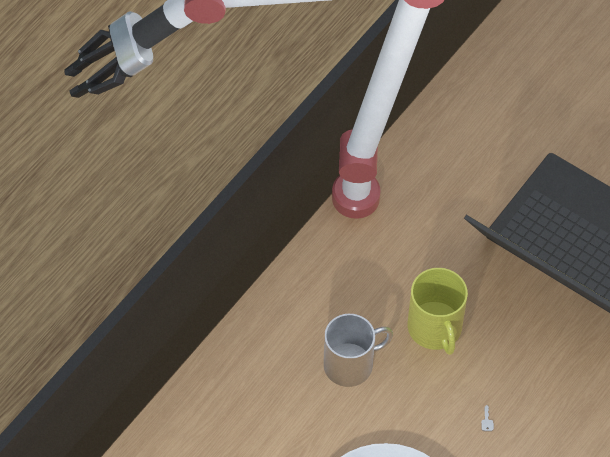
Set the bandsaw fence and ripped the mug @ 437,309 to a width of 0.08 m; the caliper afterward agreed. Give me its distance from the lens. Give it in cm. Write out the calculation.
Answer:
Real span ≈ 8.0 cm, as given
Edges: (409, 305), (463, 314)
Span in the image = √((463 − 409)² + (314 − 305)²) = 55 px
Focal length ≈ 2050 px
Depth = focal length × real span ÷ span in the image = 2050 × 8.0 ÷ 55 = 298.2 cm
